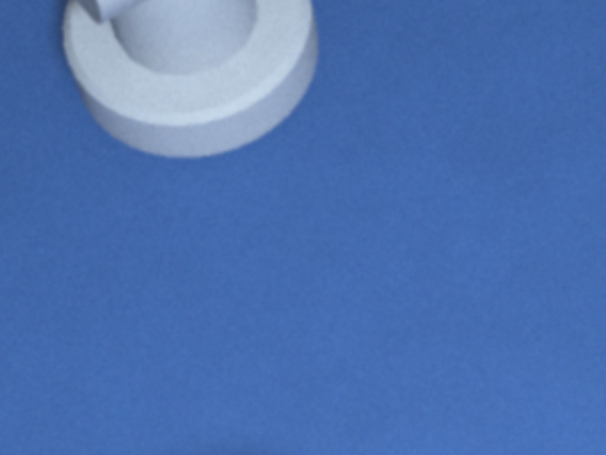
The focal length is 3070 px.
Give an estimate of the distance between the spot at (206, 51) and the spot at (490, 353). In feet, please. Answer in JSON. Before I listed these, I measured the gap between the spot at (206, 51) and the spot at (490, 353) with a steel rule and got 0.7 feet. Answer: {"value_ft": 0.7}
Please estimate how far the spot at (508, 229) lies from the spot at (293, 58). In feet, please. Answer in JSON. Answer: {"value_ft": 0.5}
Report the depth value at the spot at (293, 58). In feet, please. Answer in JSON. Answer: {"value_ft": 5.2}
